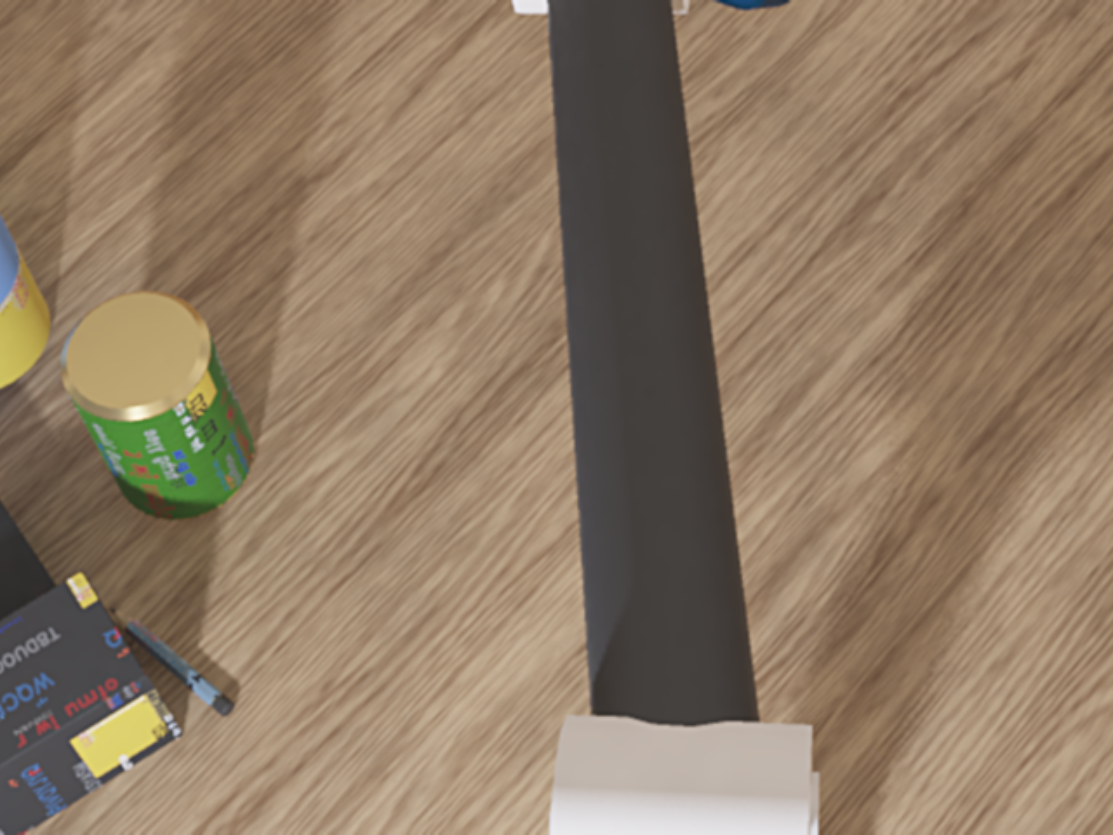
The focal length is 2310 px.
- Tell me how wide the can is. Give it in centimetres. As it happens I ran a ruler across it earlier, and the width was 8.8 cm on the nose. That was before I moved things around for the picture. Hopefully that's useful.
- 8.8 cm
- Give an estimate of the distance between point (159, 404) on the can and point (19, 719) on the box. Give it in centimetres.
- 19.8 cm
